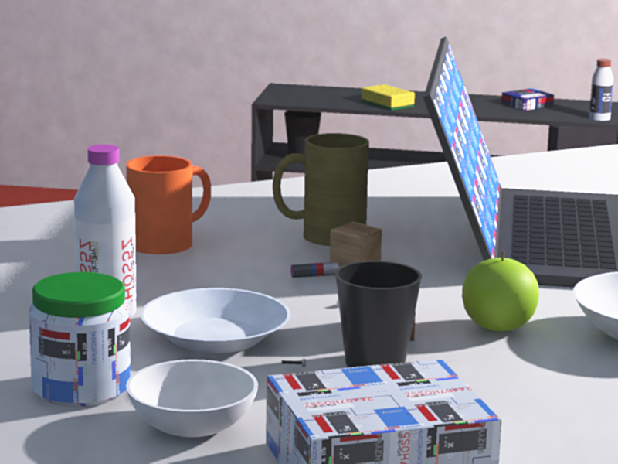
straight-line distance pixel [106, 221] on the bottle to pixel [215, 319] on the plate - 0.14 meters
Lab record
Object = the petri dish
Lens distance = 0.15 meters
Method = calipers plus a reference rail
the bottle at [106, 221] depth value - 1.53 meters
